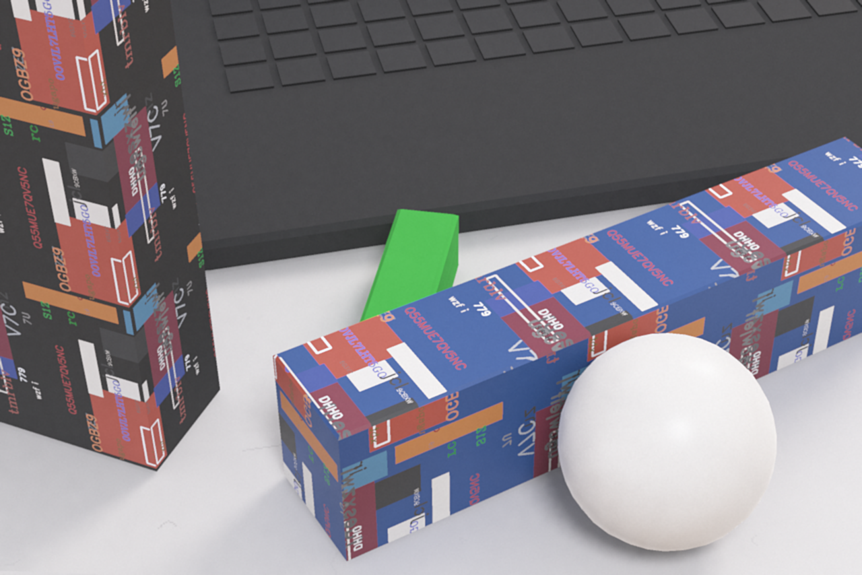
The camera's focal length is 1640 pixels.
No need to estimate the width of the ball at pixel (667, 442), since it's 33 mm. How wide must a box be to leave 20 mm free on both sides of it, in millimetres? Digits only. 73
